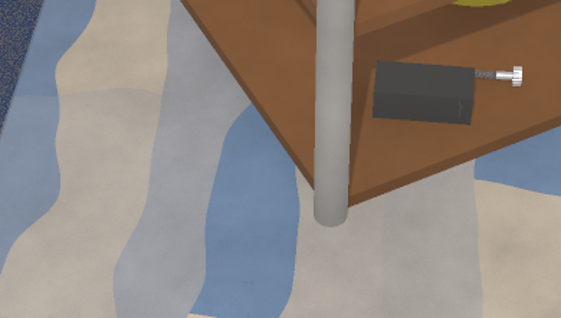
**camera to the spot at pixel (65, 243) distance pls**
104.7 cm or so.

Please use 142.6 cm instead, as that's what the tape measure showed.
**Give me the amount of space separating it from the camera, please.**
142.6 cm.

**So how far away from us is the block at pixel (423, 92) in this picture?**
It's 147.7 cm away.

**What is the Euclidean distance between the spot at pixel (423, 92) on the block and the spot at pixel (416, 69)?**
2.6 cm

